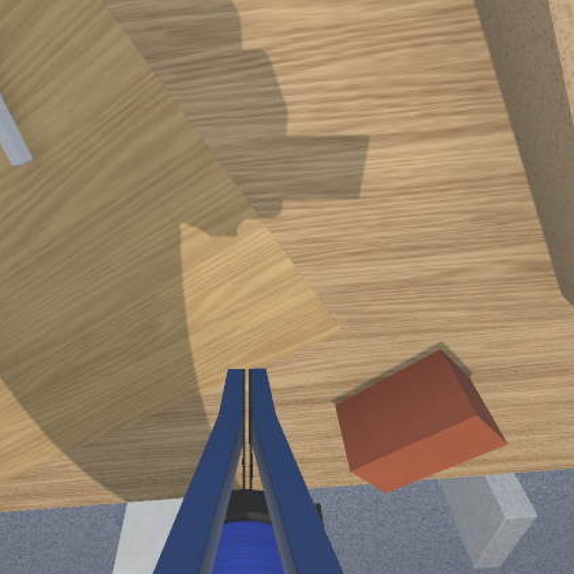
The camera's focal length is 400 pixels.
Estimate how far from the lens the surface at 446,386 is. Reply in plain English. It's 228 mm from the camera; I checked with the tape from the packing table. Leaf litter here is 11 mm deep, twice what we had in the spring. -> That's 228 mm.
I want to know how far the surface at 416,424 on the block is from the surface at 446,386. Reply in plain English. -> 26 mm
